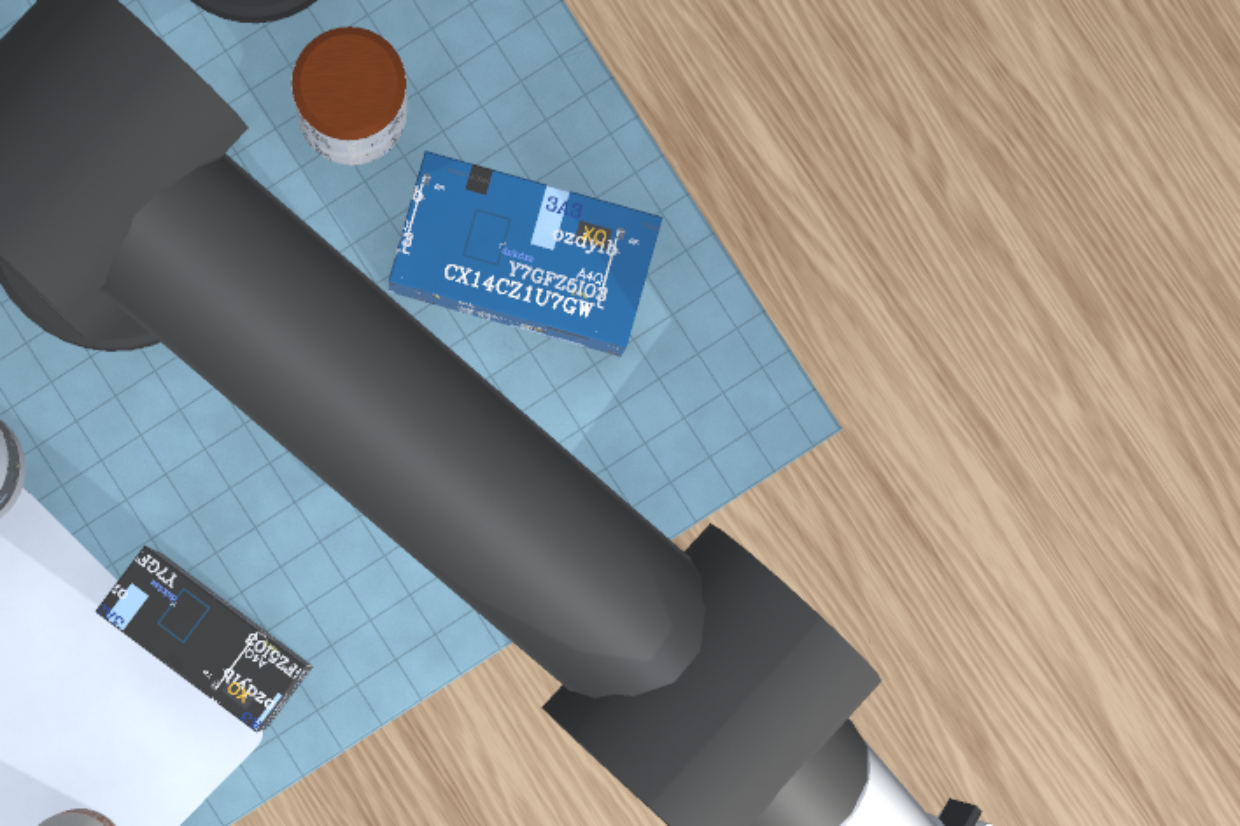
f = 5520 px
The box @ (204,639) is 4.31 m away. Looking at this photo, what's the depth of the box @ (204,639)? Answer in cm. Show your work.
Distance from the camera: about 431.0 cm, as given
So the depth is 431.0 cm.
